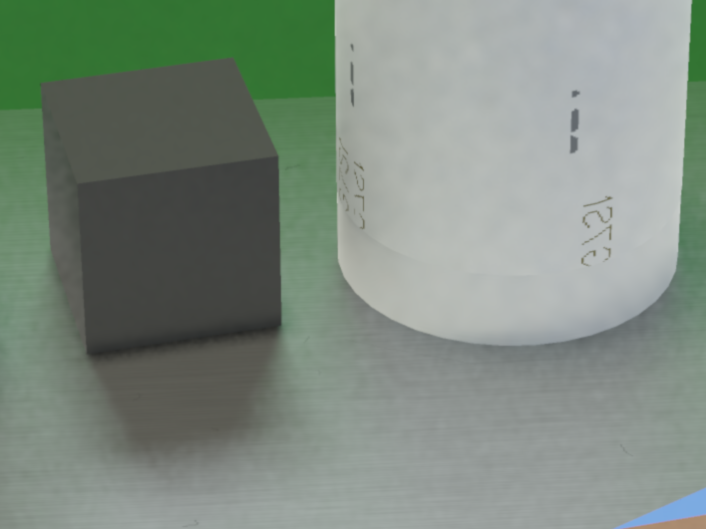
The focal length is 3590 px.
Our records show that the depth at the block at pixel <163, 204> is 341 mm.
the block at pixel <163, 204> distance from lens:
341 mm
